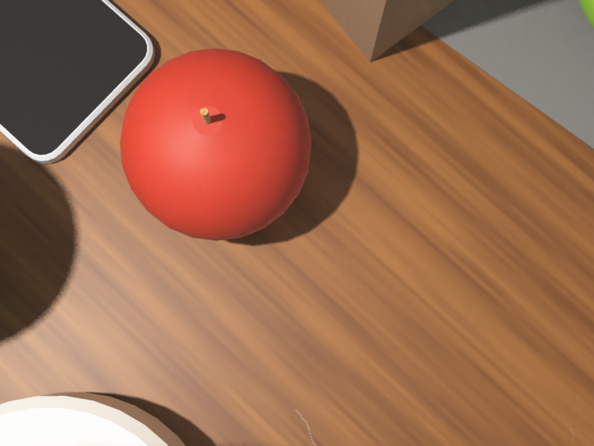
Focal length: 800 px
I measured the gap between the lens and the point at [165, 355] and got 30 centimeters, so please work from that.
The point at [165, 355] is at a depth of 30 centimeters.
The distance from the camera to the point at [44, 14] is 31.3 centimeters.
